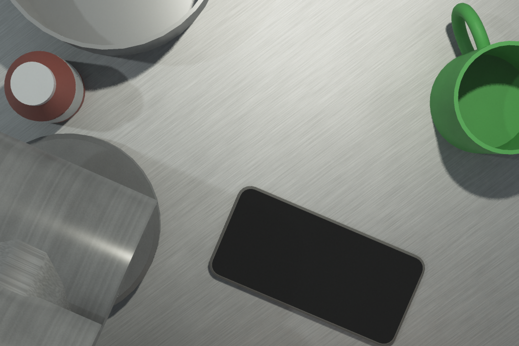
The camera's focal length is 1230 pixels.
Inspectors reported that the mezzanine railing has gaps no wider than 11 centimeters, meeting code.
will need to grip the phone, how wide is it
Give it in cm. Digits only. 7.7
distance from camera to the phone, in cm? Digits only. 96.3
